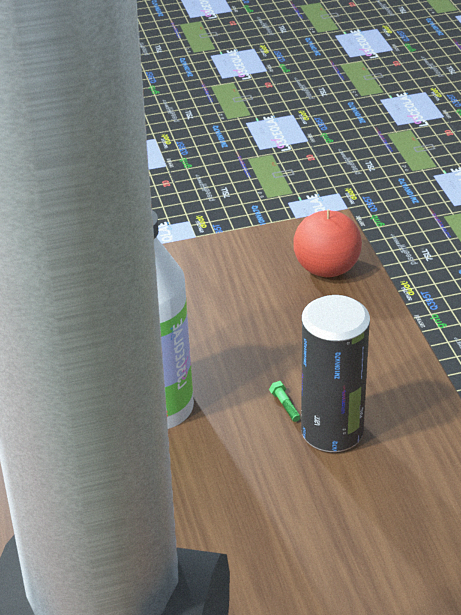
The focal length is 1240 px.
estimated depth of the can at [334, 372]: 973 millimeters
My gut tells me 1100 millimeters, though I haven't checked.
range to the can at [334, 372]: 973 millimeters
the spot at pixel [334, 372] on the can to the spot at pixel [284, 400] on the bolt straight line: 109 millimeters
